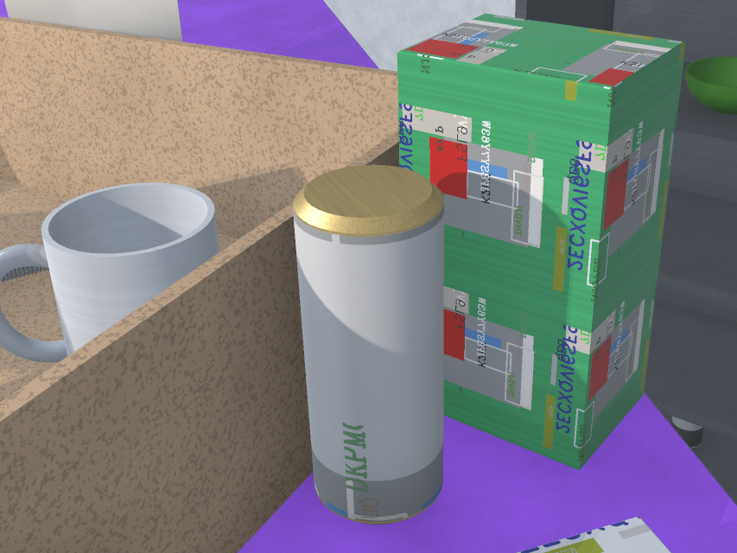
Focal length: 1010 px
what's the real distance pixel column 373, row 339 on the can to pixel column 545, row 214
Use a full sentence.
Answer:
A straight line from pixel column 373, row 339 on the can to pixel column 545, row 214 would be 3.3 in long.
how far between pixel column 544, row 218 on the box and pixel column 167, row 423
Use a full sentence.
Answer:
Pixel column 544, row 218 on the box and pixel column 167, row 423 are 6.2 in apart.
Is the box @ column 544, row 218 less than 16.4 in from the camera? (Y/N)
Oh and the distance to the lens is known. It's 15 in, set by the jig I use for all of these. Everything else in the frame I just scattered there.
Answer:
Y.
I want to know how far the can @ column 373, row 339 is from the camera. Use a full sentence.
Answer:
Measured from the camera, the can @ column 373, row 339 is 13.9 in away.
